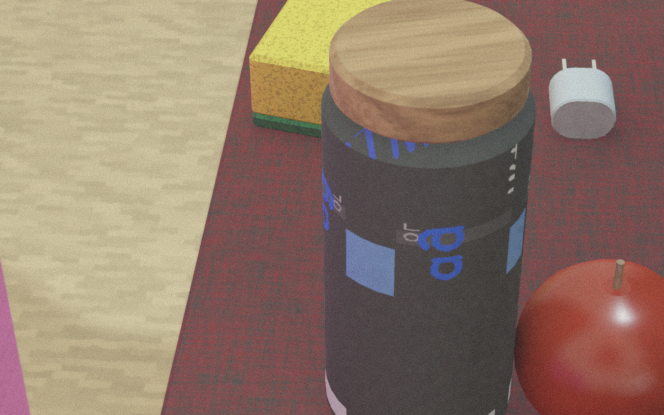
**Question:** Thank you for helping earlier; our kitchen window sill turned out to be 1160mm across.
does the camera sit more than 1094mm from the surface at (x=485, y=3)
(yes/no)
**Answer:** no

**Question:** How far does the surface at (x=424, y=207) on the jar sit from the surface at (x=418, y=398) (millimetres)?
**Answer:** 75mm

